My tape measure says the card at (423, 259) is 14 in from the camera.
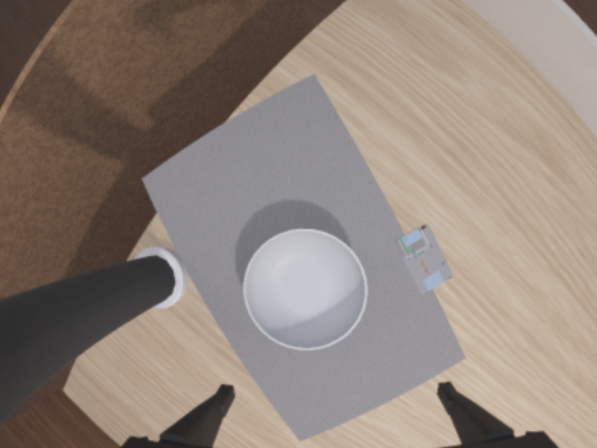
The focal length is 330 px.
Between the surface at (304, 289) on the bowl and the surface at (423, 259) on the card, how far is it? 5.5 in
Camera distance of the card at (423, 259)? 14 in
